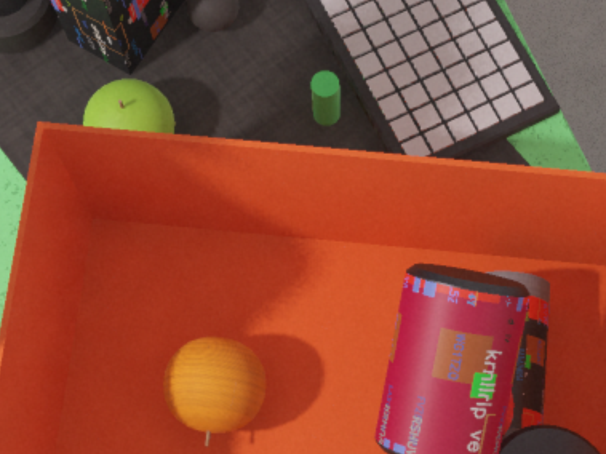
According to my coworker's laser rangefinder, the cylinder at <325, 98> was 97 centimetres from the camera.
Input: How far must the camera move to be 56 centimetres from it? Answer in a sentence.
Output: Going by the figure you gave, it's 41 centimetres.
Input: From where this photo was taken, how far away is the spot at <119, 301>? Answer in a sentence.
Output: The camera is 97.5 centimetres from the spot at <119, 301>.
